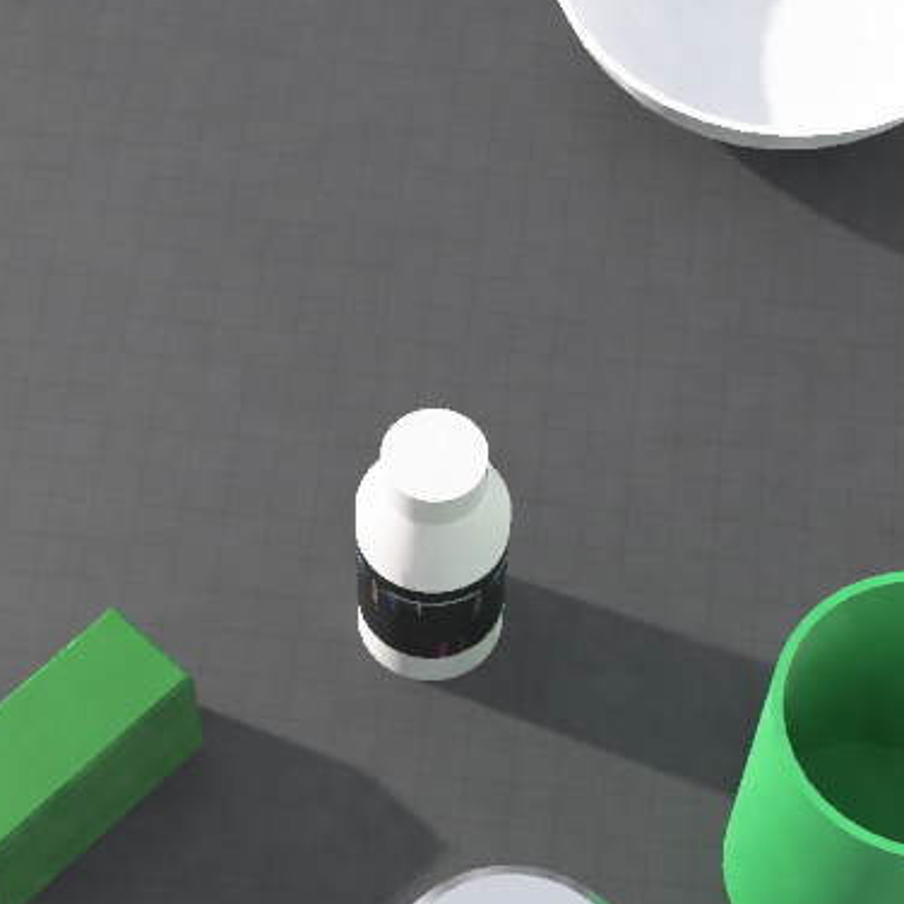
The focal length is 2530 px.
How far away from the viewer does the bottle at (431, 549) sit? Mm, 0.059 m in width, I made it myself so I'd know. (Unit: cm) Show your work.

Actual size ≈ 5.9 cm (as stated)
Edges: (357, 544), (508, 544)
Size in pixels = 508 - 357 = 151 px
Distance = focal length * actual size / size in pixels = 2530 * 5.9 / 151 = 98.9 cm
